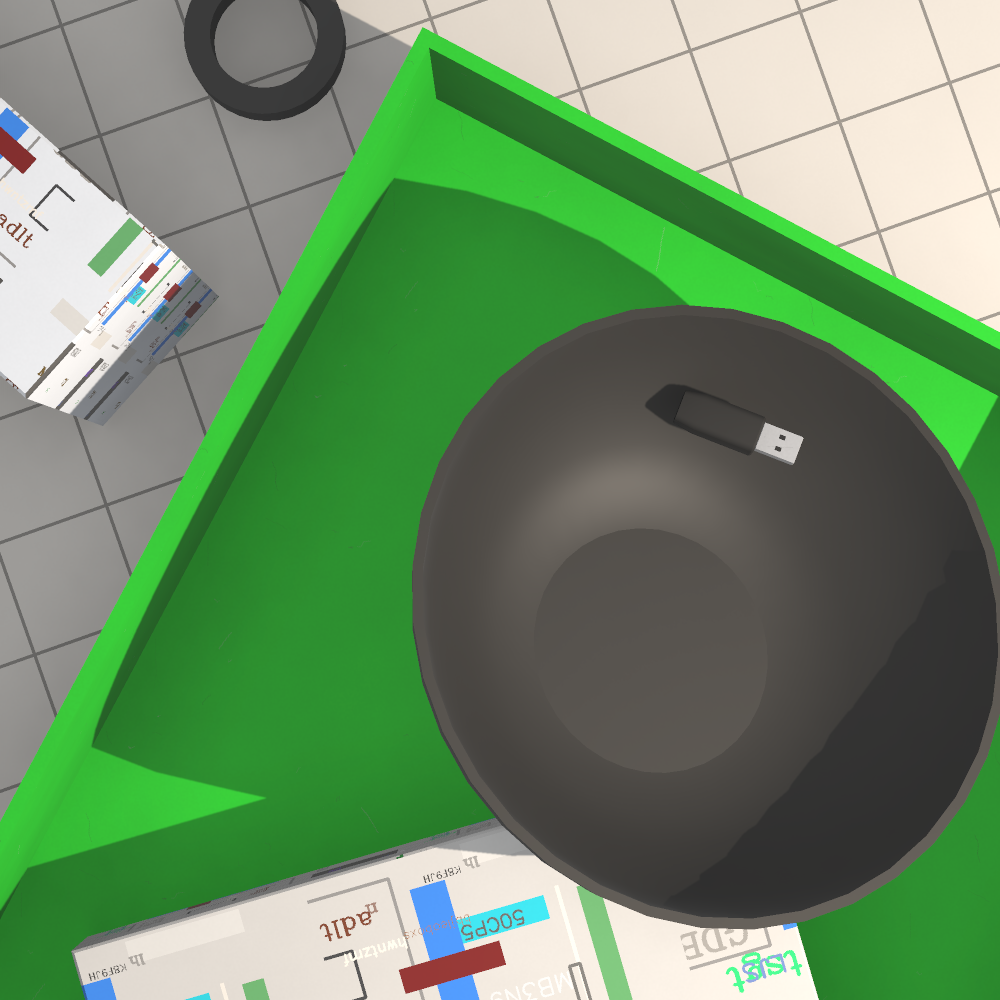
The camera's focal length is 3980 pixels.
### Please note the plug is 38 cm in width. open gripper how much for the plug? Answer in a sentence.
It looks closer to 1 cm, so I'd double-check that 38 cm.

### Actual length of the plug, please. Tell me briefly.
Probably 4 cm.

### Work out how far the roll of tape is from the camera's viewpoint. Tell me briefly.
118 cm or so.

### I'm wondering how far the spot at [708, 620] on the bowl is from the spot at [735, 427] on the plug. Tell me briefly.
Roughly 6 cm.

